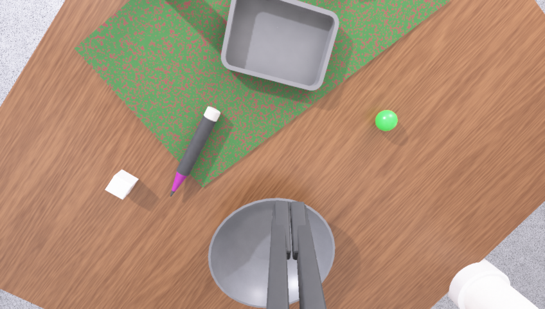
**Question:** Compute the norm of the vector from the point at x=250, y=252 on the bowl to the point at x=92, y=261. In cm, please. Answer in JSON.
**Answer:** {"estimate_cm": 21.5}

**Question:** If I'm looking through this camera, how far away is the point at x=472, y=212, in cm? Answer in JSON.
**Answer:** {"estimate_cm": 41.8}

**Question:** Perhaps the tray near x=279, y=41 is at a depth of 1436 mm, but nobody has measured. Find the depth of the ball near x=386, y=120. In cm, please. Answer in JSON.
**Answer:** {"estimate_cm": 33.6}

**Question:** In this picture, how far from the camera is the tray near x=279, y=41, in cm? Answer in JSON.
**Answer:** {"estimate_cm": 31.5}

